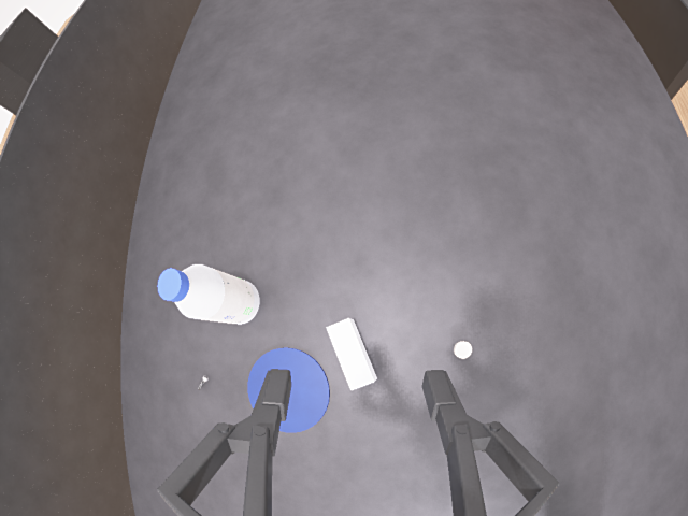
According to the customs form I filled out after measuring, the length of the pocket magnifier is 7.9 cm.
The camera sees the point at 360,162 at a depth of 42.2 cm.
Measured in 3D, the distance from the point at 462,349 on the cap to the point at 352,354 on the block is 11.7 cm.
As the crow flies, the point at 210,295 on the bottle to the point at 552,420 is 39.3 cm.
